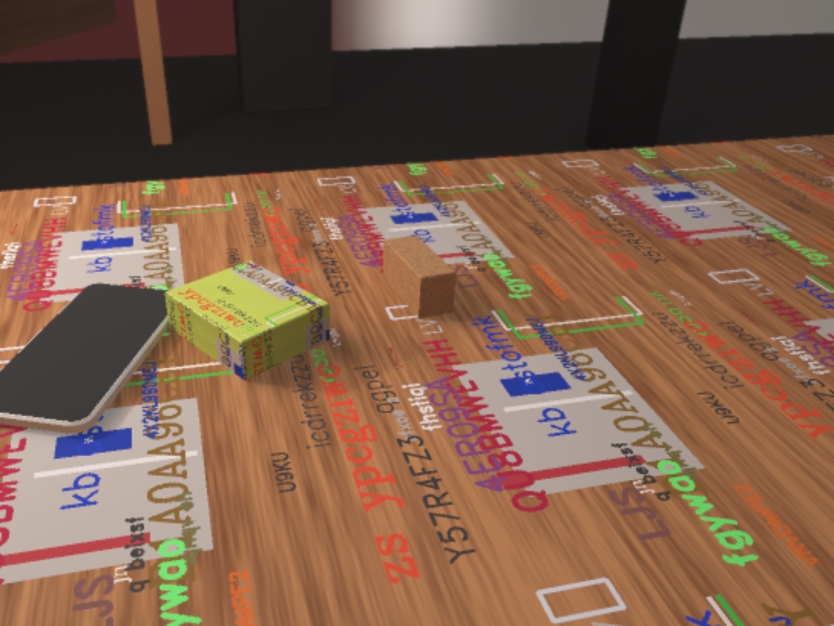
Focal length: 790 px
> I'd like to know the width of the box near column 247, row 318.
Around 8.5 centimetres across.
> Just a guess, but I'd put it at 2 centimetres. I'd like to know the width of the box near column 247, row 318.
Looks like 8.5 centimetres.
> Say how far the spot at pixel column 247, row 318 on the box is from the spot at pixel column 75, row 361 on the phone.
Roughly 10.7 centimetres in a straight line.
